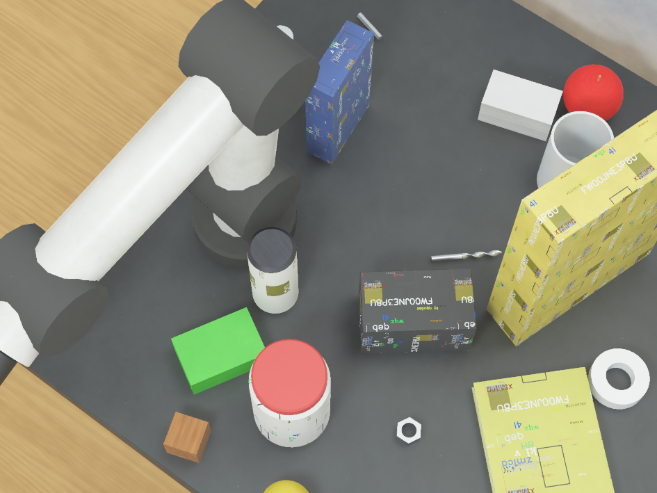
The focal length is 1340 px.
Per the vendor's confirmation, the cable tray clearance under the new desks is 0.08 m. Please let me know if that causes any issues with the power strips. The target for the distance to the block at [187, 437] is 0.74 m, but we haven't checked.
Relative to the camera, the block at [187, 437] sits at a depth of 1.44 m.
